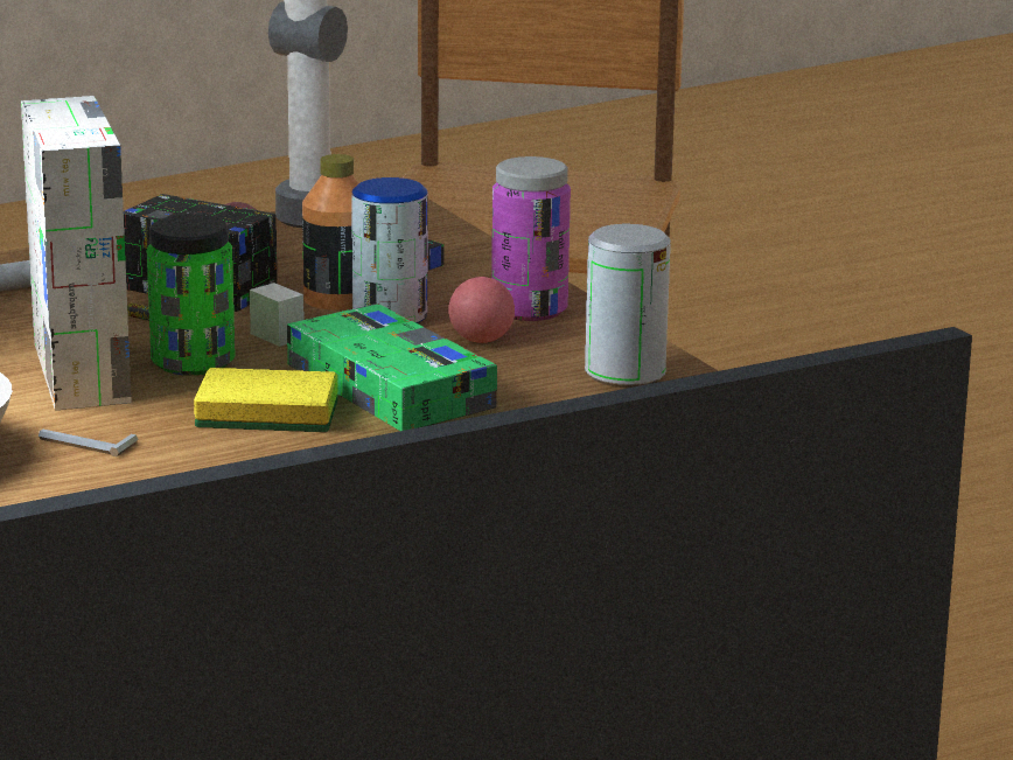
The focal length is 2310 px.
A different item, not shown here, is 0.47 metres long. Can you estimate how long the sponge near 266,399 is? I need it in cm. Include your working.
Depth ≈ 181.6 cm
Opposite edges: (195, 397), (336, 402)
Size in pixels = √((336 − 195)² + (402 − 397)²) = 141 px
Real size = depth × size in pixels / focal length = 181.6 × 141 / 2310 = 11.1 cm
